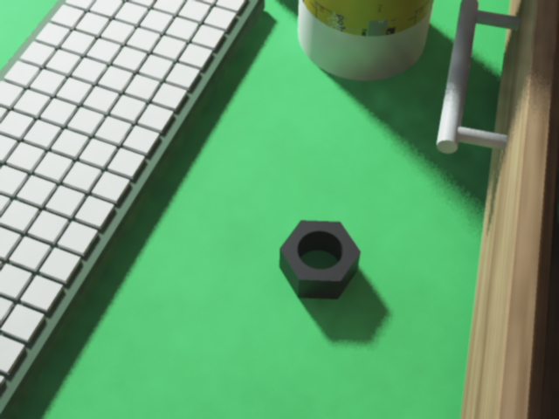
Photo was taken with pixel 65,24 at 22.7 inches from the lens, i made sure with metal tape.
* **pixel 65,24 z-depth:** 22.7 inches.
